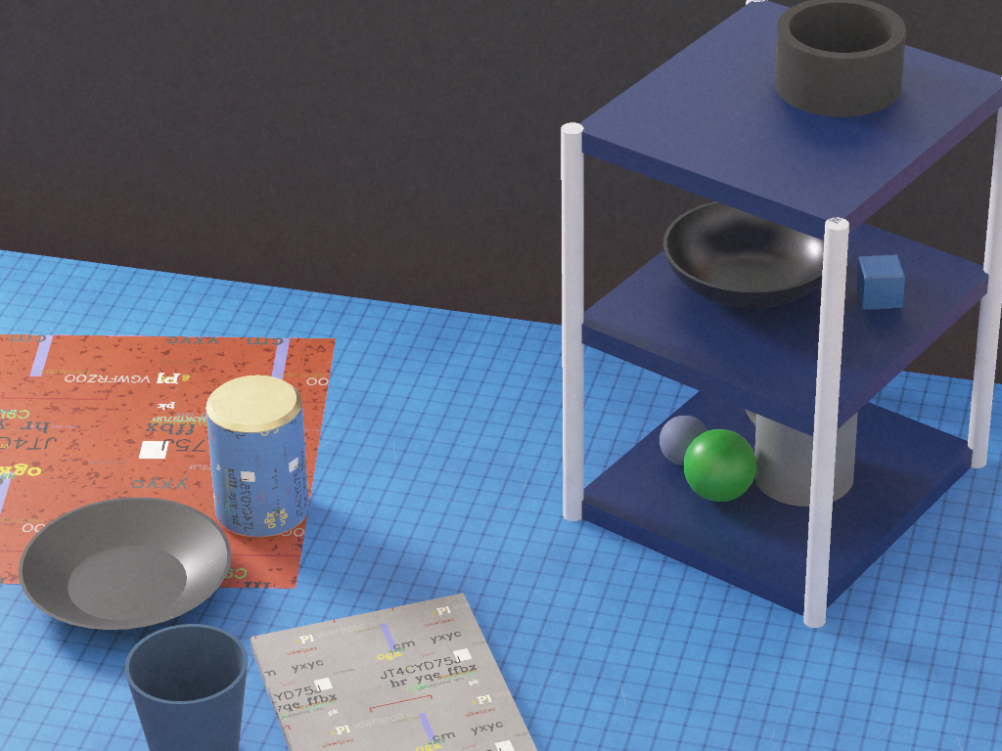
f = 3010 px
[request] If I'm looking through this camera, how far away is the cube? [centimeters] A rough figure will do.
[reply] 226
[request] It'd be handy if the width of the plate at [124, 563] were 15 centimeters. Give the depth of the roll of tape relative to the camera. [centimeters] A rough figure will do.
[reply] 215
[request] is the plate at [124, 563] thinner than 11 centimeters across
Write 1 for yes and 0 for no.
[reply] 0
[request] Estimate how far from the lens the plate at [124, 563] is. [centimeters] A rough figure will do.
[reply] 232
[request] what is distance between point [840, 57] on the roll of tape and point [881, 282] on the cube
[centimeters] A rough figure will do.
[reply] 19
